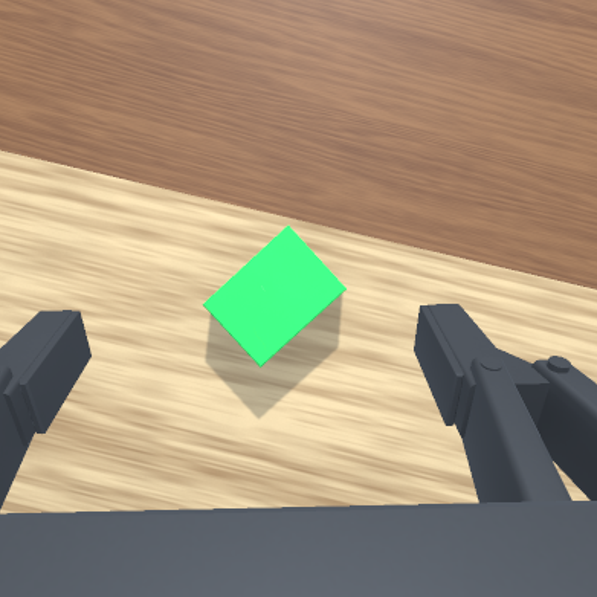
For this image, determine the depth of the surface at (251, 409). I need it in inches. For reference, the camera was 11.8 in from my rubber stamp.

10.7 in

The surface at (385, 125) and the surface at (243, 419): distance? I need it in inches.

7.2 in

